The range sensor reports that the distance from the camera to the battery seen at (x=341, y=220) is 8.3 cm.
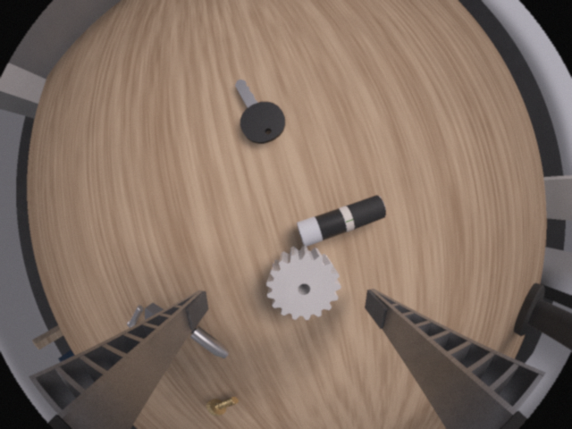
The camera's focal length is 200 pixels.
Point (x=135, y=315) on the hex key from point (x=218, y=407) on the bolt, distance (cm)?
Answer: ~9.5 cm
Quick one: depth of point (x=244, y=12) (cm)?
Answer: ~8.8 cm
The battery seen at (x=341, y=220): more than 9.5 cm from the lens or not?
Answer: No
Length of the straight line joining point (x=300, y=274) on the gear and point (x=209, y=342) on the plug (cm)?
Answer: ~7.3 cm
